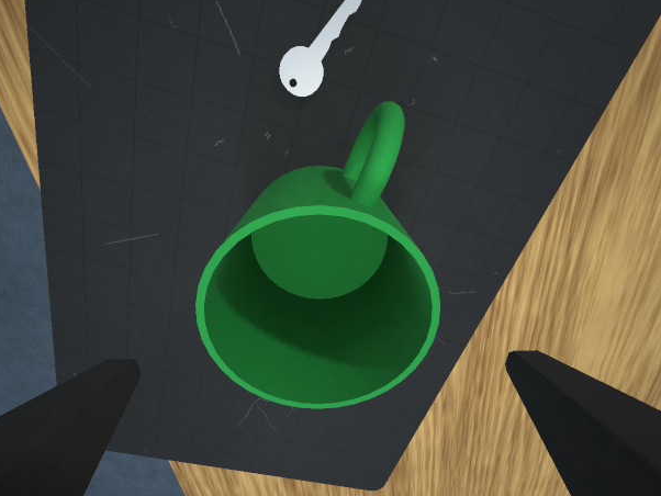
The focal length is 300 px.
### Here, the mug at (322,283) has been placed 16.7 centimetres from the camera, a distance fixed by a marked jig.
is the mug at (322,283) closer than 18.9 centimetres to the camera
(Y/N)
Y.

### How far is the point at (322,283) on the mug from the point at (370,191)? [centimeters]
8.9 centimetres.

